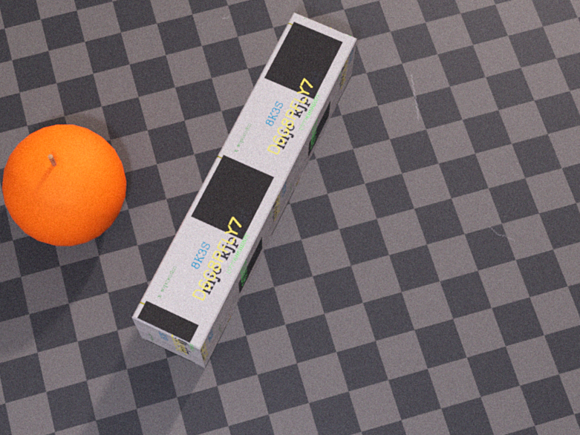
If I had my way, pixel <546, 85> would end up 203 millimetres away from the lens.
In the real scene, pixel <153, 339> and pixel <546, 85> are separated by 267 millimetres, point to point.
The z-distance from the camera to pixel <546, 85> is 635 millimetres.
